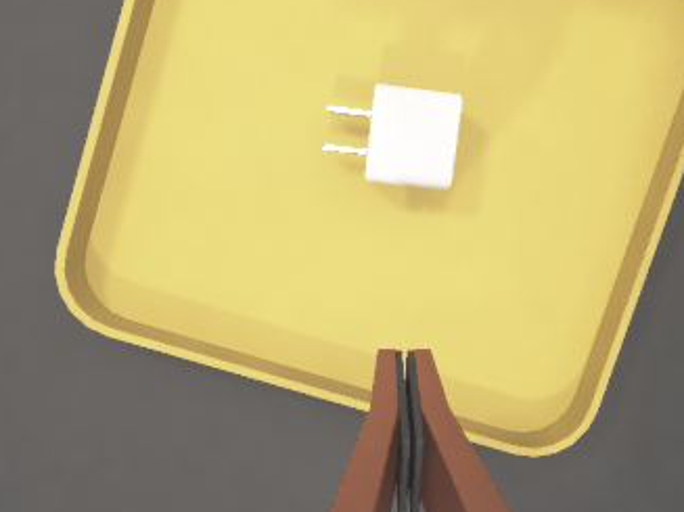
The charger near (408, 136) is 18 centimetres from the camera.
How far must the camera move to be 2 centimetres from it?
That comes to 16 centimetres.
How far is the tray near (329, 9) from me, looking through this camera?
The depth is 19.6 centimetres.
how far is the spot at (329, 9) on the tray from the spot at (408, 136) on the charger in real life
5.5 centimetres
